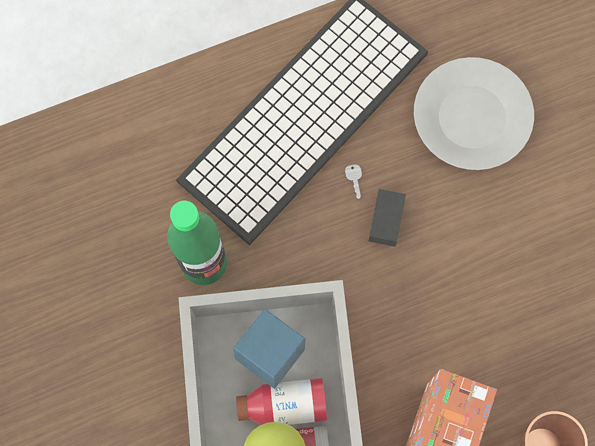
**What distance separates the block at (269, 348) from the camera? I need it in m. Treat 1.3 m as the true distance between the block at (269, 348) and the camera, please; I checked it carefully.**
1.3 m.

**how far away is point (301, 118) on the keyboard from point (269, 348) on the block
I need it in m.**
0.34 m

